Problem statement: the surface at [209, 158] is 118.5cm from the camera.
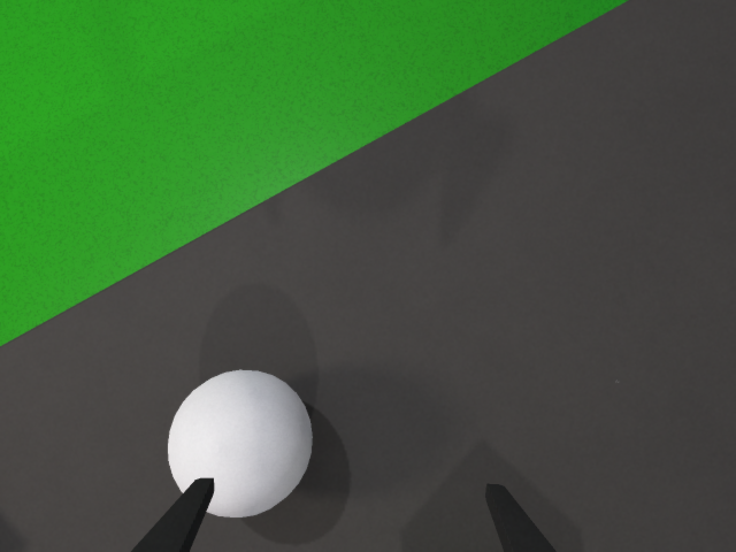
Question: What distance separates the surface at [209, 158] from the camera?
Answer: 118.5cm.

